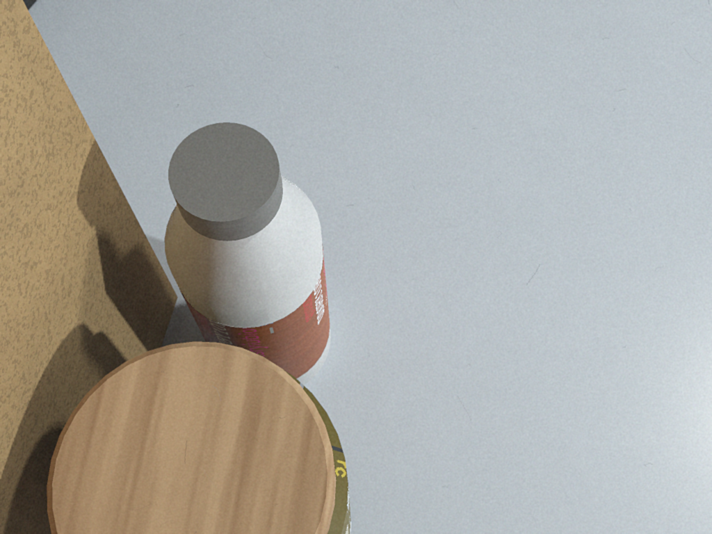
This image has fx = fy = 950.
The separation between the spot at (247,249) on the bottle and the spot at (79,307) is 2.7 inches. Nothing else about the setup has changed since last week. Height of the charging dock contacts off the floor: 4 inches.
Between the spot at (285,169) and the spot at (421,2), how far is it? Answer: 4.8 inches
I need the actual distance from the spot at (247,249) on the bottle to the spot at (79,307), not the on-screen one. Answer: 2.7 inches
